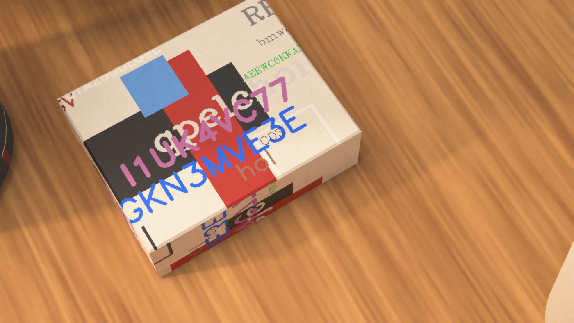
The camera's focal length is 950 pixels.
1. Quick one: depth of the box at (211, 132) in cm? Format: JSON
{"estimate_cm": 33.1}
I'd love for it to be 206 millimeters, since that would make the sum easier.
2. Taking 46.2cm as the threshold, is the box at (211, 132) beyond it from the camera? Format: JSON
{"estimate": false}
